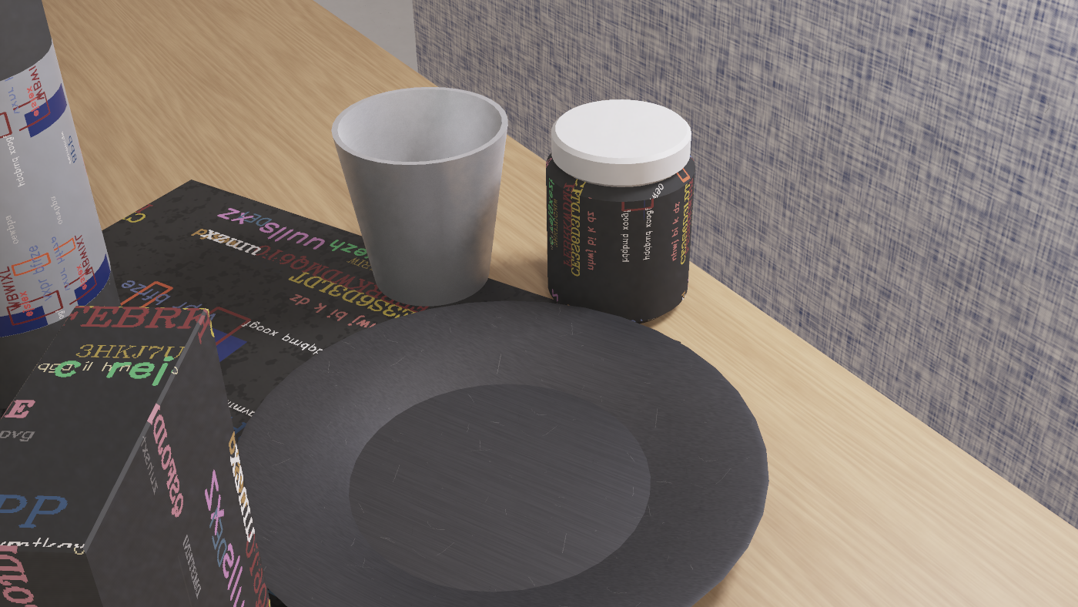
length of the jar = 10.6 centimeters.
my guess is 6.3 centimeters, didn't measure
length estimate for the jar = 10.6 centimeters.
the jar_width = 7 centimeters.
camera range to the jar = 55.8 centimeters.
